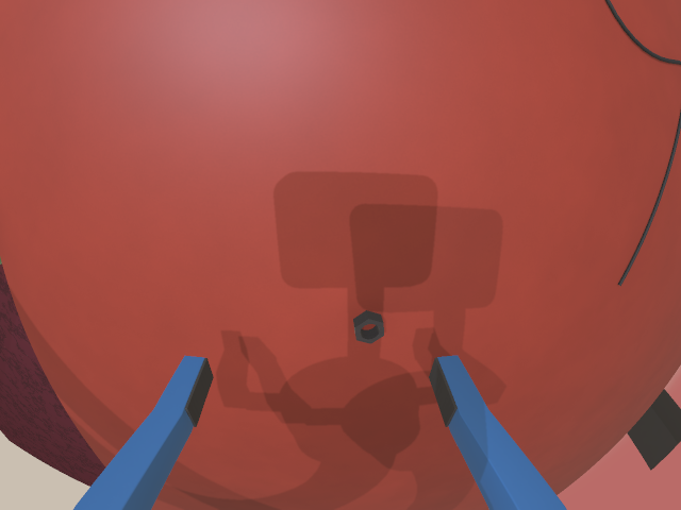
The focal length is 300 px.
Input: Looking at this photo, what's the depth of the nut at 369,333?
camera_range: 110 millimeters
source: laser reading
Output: 110 millimeters.
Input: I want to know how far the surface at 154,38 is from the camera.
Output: 63 millimeters.
